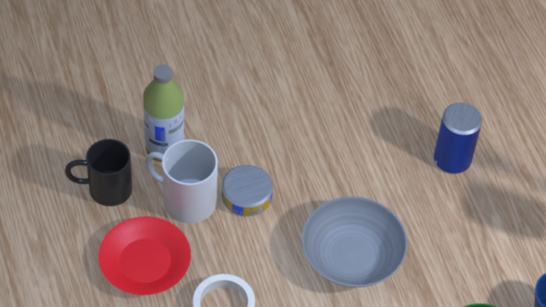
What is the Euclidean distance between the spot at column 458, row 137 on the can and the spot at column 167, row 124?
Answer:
roughly 0.48 meters
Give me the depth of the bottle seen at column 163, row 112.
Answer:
roughly 2.38 meters
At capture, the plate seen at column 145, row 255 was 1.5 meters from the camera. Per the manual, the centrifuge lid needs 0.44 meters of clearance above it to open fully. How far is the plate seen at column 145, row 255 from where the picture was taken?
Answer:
1.5 meters
